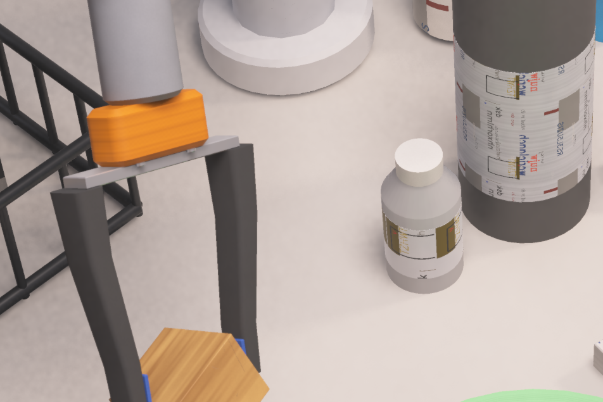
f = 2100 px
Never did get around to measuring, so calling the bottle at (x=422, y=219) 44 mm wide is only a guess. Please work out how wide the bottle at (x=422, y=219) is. 50 mm
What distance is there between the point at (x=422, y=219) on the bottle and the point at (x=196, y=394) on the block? 333 mm
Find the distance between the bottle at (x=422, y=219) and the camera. 1320 mm
